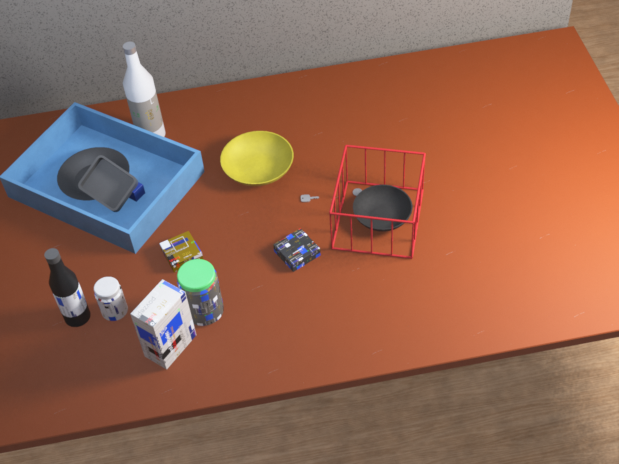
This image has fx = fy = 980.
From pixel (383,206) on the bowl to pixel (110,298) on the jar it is 0.69 metres.
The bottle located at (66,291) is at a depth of 2.1 metres.
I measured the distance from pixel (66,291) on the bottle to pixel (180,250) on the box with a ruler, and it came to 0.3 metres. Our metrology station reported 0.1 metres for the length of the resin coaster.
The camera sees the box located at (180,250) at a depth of 2.27 metres.
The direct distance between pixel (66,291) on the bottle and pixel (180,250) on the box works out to 0.3 metres.
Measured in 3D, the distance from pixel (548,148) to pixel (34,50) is 1.34 metres.
